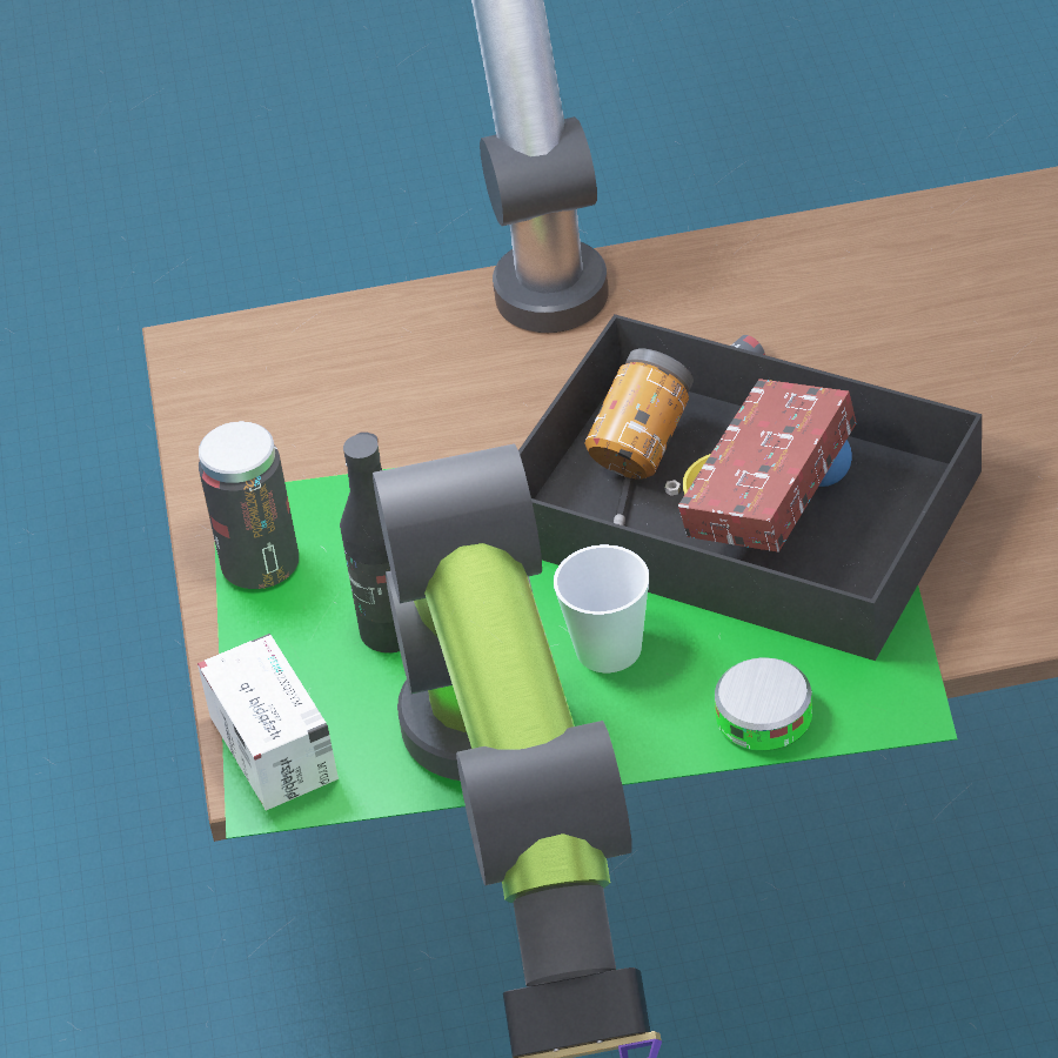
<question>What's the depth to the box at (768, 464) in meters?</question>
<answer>Its depth is about 2.92 m.</answer>
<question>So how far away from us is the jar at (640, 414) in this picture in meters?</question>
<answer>Somewhere near 2.99 m.</answer>
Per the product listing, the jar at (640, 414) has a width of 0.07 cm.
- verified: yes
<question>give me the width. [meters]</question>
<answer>It looks closer to 0.07 m, so I'd double-check that 0.07 cm.</answer>
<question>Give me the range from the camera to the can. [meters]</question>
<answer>It's roughly 2.8 m from the lens.</answer>
